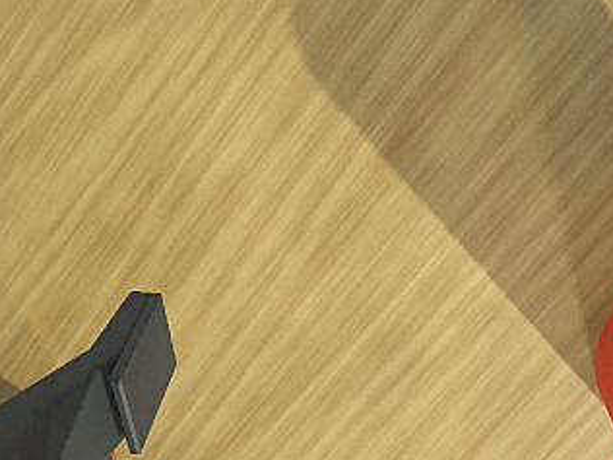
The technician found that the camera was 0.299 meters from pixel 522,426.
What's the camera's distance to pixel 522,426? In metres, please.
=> 0.299 meters
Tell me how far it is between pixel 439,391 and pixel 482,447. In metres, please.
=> 0.03 meters
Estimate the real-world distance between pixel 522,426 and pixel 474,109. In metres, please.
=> 0.129 meters
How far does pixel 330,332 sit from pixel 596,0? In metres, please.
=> 0.157 meters
